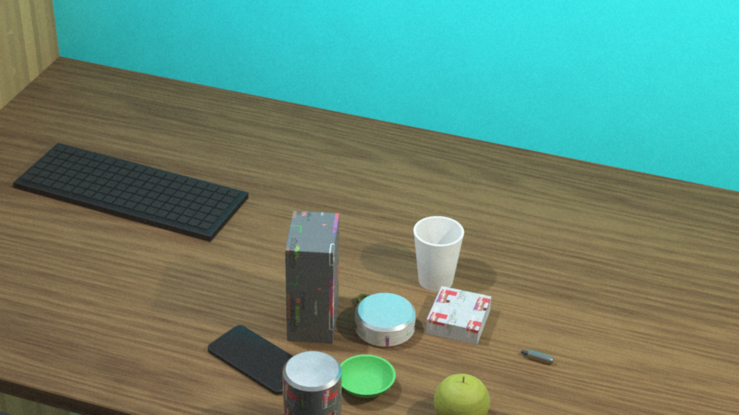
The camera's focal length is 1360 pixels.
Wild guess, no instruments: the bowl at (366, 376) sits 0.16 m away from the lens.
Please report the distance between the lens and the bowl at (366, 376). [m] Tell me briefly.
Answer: Depth: 1.85 m.
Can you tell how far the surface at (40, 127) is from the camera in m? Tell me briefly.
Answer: 2.35 m, roughly.
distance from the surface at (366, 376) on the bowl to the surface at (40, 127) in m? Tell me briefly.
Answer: Roughly 0.84 m in a straight line.
